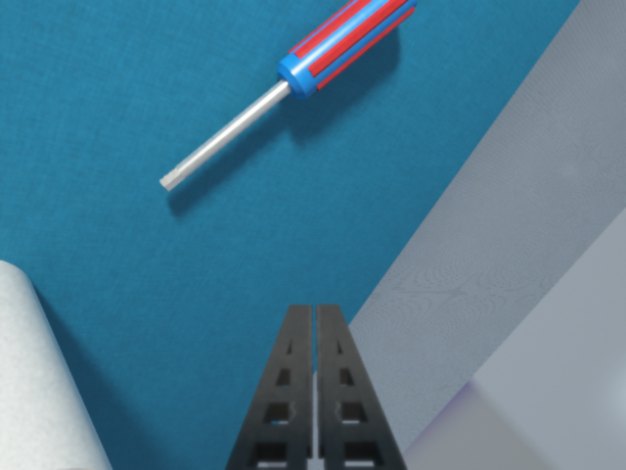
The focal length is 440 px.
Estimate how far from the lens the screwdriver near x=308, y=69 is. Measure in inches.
7.8 inches.

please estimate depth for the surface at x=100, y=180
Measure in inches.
7.8 inches.

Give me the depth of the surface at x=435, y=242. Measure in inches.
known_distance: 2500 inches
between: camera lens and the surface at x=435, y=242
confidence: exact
About 85.8 inches, going by the photo. Is 2500 inches a typo?

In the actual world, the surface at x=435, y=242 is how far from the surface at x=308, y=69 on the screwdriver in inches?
81.7 inches.

